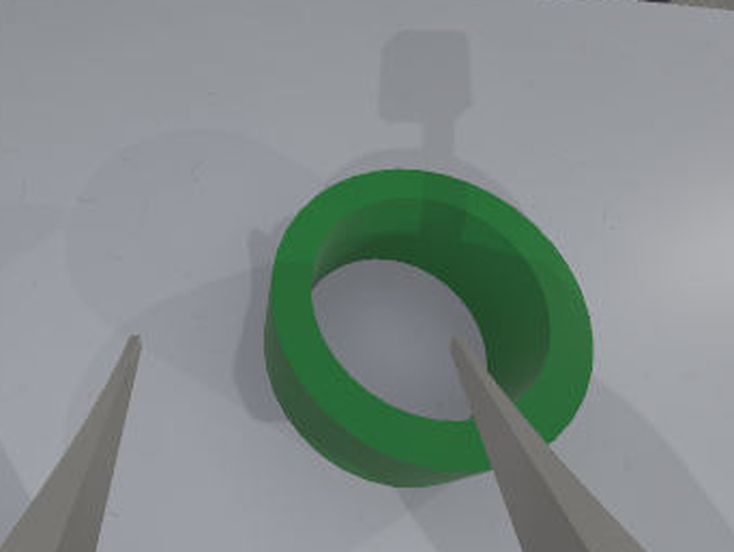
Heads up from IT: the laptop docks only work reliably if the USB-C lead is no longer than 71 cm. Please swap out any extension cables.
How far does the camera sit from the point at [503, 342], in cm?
21.1
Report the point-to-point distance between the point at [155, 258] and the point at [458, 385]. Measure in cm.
13.2
